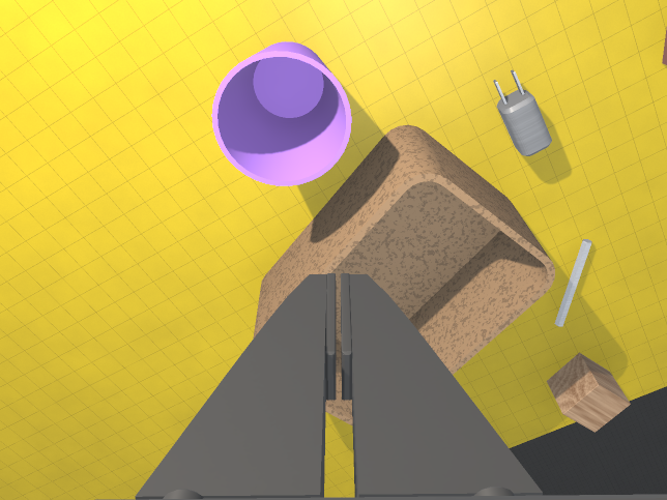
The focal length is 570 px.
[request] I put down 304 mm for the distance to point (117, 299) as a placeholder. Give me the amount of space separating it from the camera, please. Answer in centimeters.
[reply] ~47.9cm.
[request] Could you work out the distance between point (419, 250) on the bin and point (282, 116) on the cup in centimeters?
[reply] ~15.3cm.
